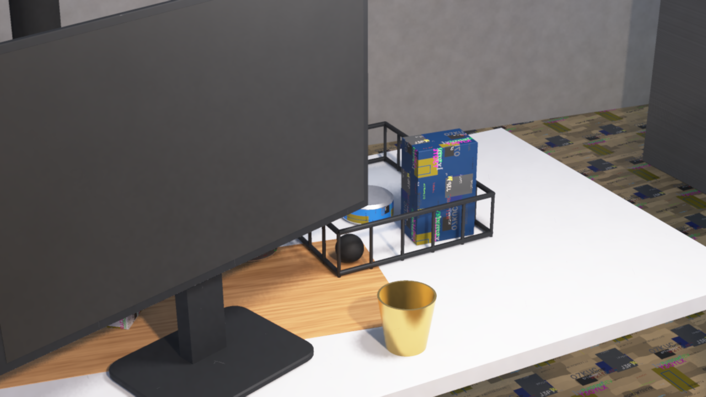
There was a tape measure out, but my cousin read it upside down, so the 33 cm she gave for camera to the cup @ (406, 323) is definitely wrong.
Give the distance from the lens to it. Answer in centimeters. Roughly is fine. 139
